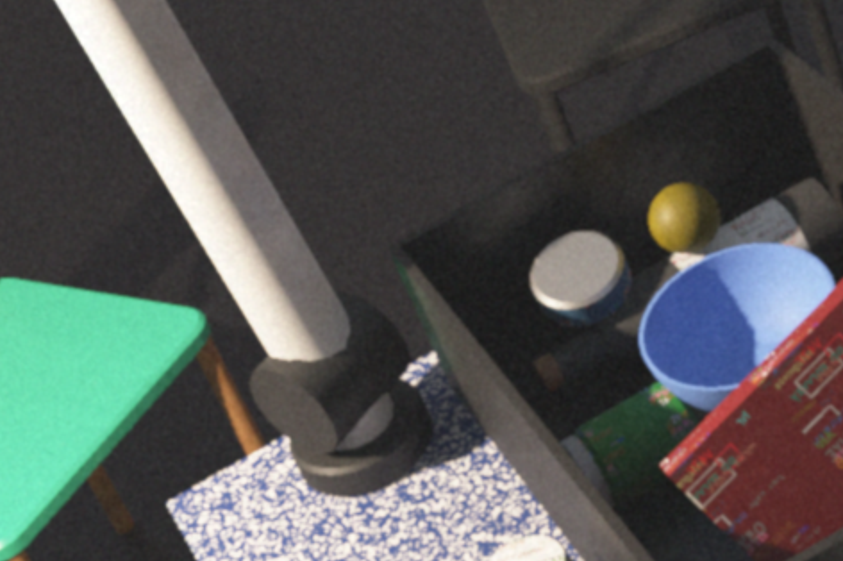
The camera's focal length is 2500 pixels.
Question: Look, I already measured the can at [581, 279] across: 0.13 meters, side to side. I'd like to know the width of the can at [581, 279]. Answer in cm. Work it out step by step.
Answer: True size: about 13.0 cm (as stated)
So the width is 13.0 cm.
